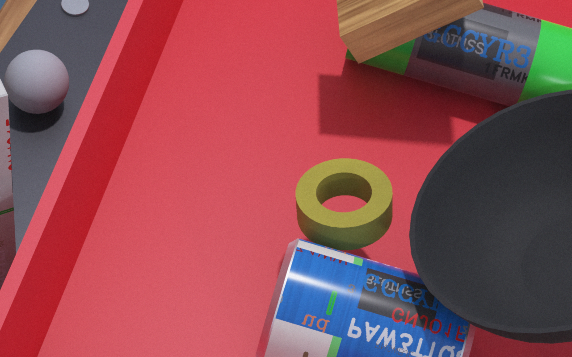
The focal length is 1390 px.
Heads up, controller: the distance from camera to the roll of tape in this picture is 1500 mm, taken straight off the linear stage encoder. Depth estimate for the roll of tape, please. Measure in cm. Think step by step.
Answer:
Depth ≈ 150.0 cm, as given
So the depth is 150.0 cm.
